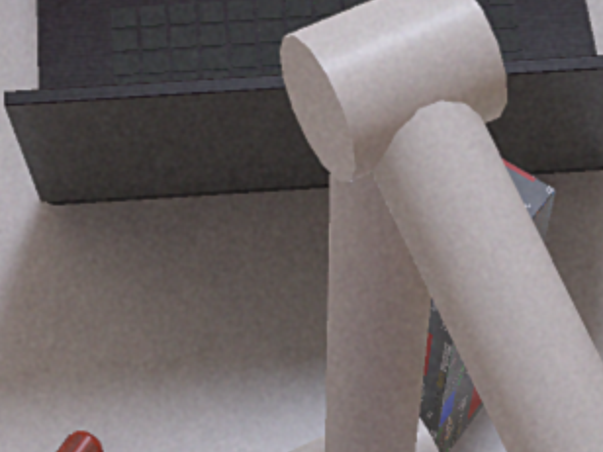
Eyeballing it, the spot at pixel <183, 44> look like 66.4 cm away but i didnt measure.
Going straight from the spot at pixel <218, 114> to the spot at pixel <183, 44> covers 23.8 cm.
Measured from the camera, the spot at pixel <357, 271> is 81.5 cm away.
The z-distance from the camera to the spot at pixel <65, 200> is 122 cm.
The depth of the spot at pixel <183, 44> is 127.9 cm.
